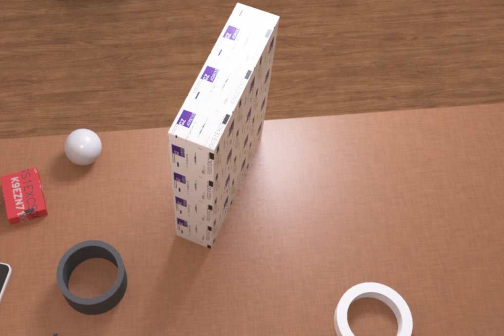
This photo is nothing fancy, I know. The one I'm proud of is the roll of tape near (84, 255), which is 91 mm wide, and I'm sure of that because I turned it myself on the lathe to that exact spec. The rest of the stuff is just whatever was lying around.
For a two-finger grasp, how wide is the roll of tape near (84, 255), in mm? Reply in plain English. The stated value is 91 mm.
